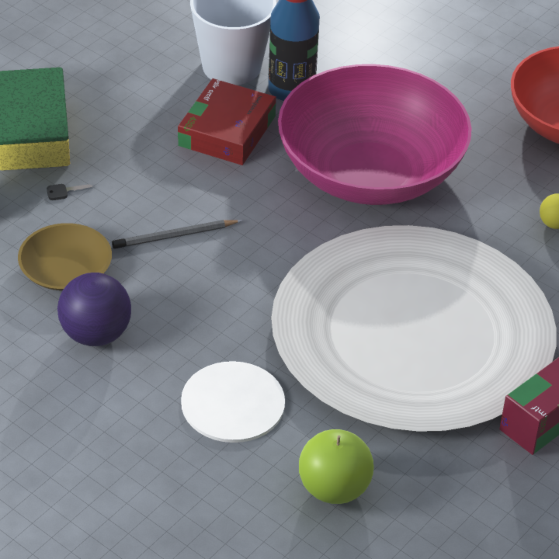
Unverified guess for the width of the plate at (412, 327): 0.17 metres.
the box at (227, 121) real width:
0.08 metres
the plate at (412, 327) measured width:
0.26 metres
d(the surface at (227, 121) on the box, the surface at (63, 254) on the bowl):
0.23 metres
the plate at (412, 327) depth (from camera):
1.71 metres
